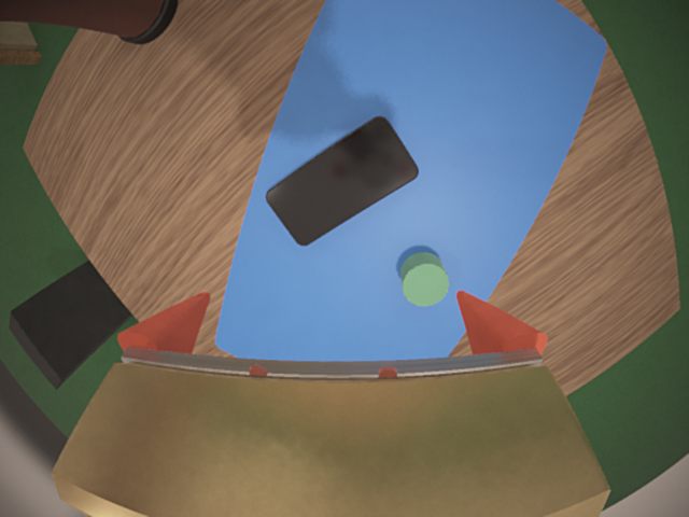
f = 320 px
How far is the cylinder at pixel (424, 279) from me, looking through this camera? 31.6cm
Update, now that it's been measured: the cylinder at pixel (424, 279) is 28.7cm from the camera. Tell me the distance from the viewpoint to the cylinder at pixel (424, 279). 28.7cm
